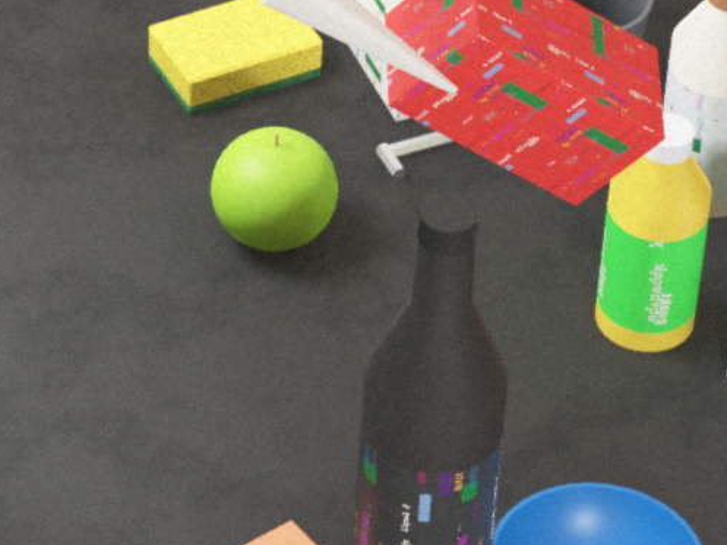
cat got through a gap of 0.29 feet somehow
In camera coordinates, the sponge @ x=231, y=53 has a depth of 8 feet.
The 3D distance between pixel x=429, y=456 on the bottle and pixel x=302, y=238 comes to 1 foot.
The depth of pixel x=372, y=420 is 7 feet.
